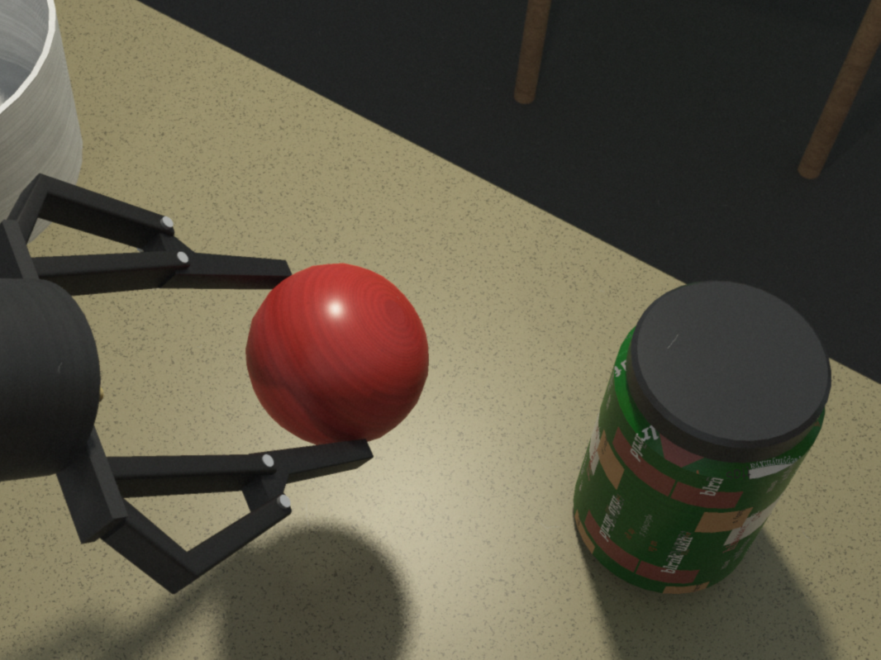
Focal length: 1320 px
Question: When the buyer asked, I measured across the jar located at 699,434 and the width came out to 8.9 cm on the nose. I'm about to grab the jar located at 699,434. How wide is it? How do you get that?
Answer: Real size ≈ 8.9 cm (from the question)
Answer: 8.9 cm
